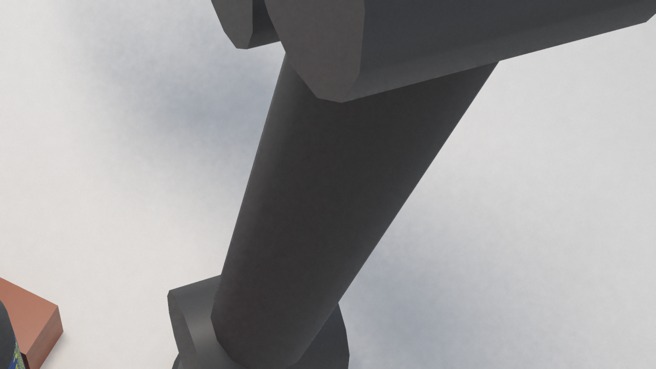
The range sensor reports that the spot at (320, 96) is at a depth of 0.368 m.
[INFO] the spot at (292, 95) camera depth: 0.461 m
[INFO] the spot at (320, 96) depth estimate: 0.368 m
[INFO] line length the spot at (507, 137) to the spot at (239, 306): 0.587 m
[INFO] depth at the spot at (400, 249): 1.136 m
